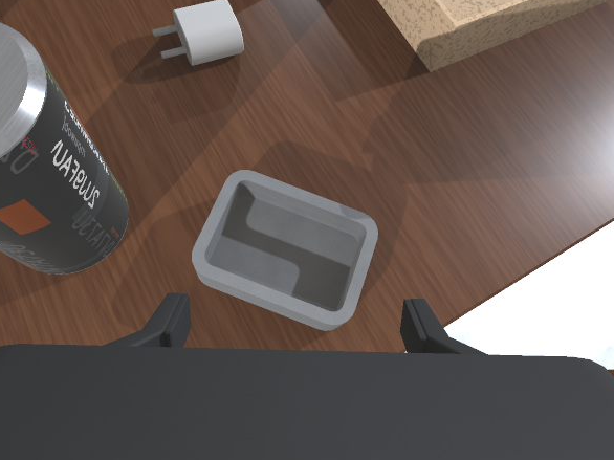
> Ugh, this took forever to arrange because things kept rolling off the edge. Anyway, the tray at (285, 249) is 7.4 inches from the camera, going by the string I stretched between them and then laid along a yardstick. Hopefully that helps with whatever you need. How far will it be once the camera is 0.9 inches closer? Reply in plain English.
That would be 6.5 inches.
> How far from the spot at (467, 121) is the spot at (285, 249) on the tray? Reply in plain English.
The Euclidean distance from the spot at (285, 249) on the tray to the spot at (467, 121) measures 4.6 inches.
